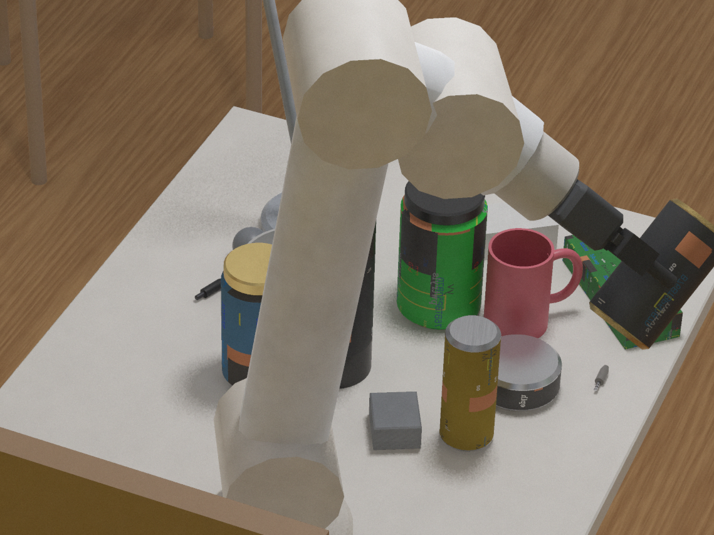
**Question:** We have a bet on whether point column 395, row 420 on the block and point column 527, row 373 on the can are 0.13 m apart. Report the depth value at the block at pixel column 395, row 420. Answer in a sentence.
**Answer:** Its depth is about 2.48 m.

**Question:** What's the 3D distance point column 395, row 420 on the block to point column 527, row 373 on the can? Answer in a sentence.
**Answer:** That's roughly 0.15 m.

